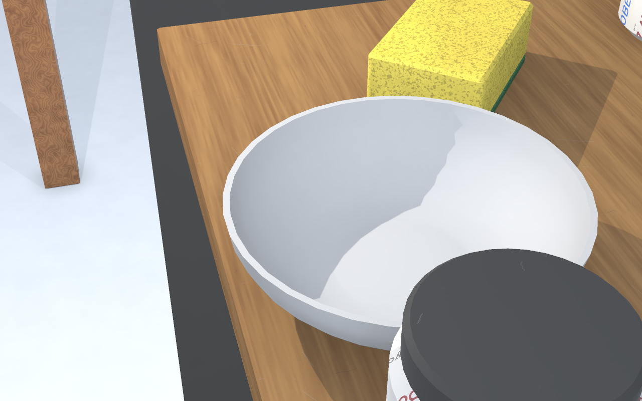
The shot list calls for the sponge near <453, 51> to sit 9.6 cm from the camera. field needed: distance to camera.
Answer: Approx. 50 cm.
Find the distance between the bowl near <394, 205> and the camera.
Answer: Approx. 45.2 cm.
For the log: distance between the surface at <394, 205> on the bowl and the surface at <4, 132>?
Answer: Approx. 148.9 cm.
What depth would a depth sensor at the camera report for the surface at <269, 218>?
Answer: Approx. 42.3 cm.
